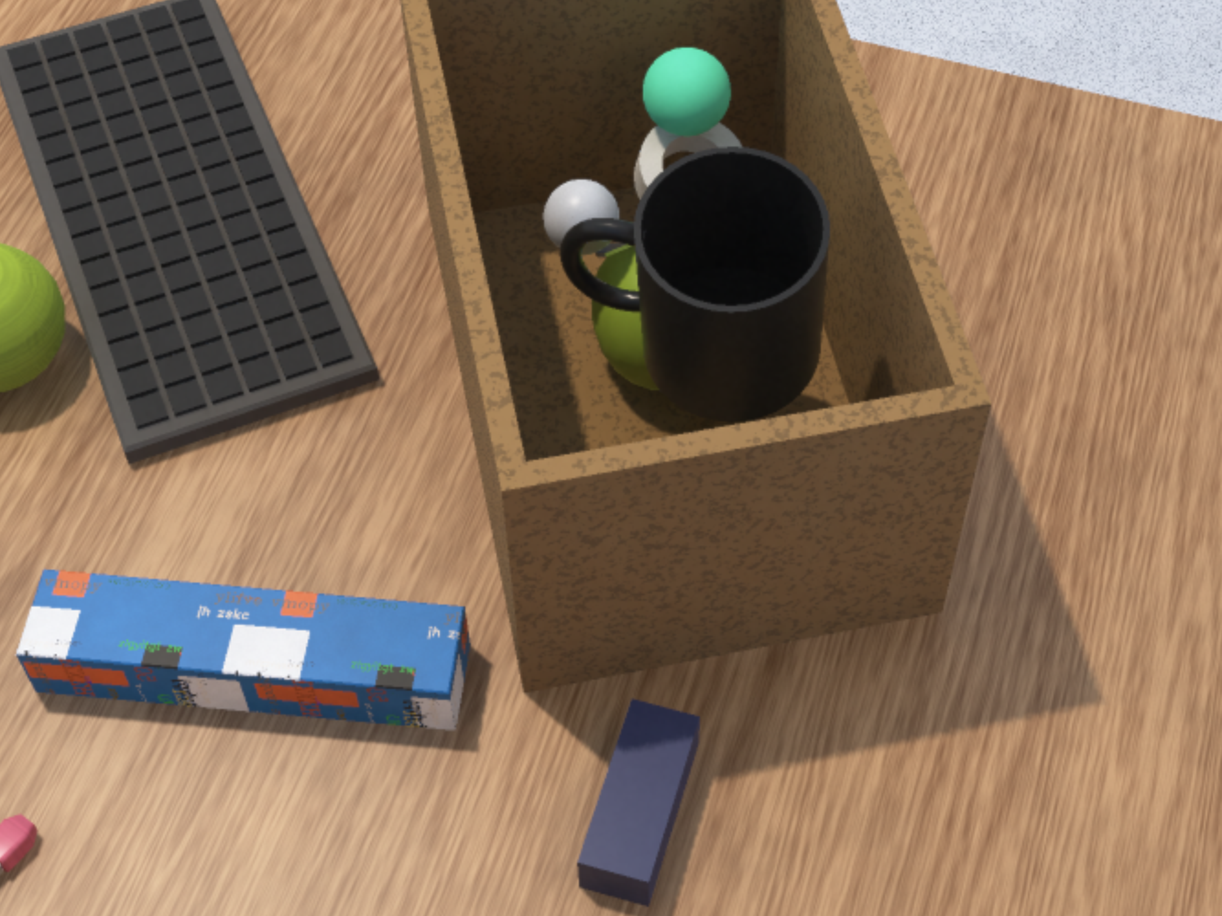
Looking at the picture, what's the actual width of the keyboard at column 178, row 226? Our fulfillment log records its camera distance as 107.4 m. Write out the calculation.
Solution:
107.4 m can't be right, so I'll go by the picture.
Distance from the camera ≈ 107.4 cm
Edge pixels: (59, 256), (294, 177)
Size in pixels = √((294 − 59)² + (256 − 177)²) = 248 px
Focal length ≈ 2020 px
Real size = distance from the camera × size in pixels ÷ focal length = 107.4 × 248 ÷ 2020 = 13.2 cm
